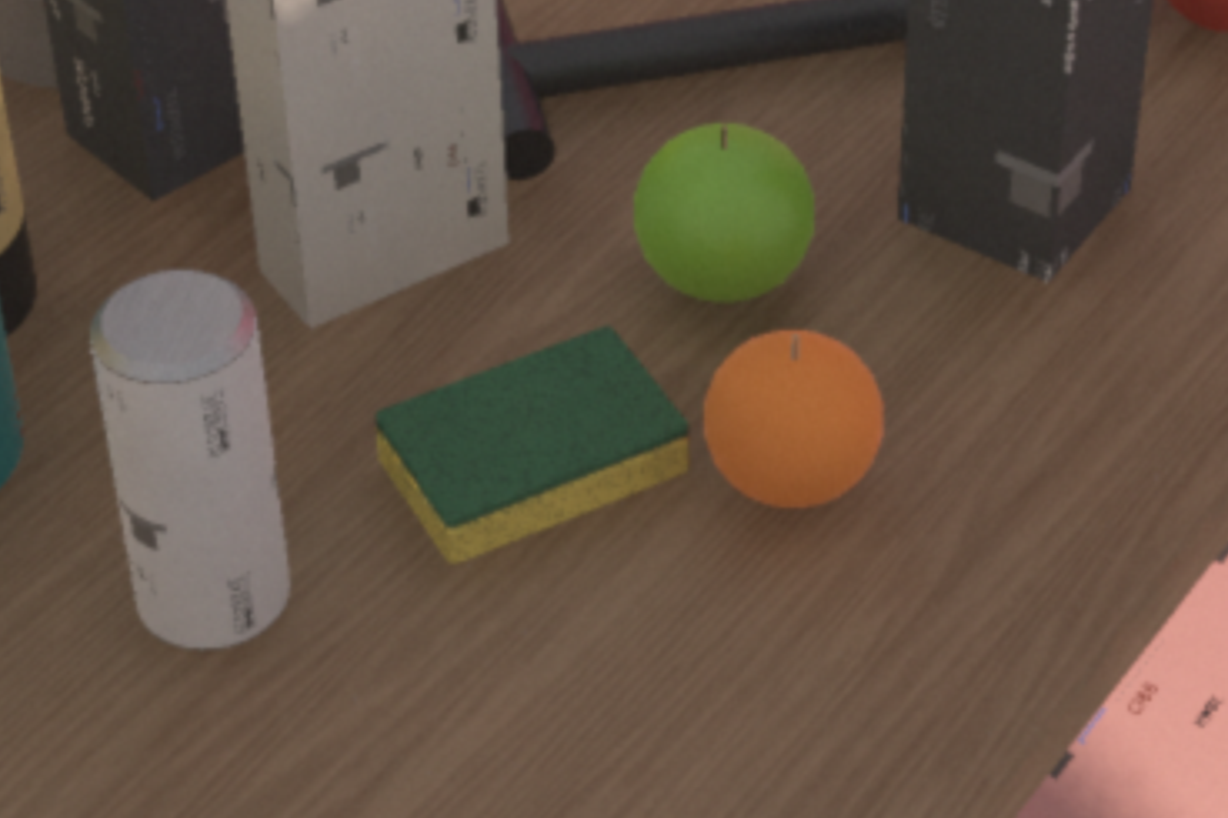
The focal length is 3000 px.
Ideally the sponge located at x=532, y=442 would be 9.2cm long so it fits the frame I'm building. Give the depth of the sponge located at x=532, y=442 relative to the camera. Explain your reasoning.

Physical size ≈ 10.1 cm
Endpoints: (401, 493), (658, 390)
Apparent size = sqrt((658 - 401)^2 + (493 - 390)^2) = 277 px
Distance = focal length * physical size / apparent size = 3000 * 10.1 / 277 = 109.4 cm
